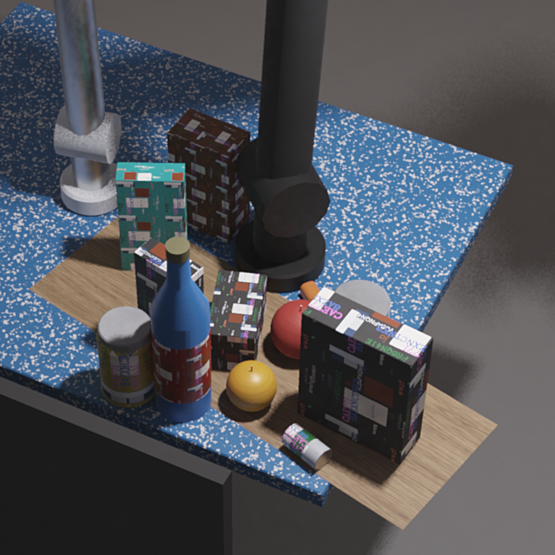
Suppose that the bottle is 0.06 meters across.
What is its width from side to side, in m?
0.06 meters
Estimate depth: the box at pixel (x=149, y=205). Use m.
1.86 meters
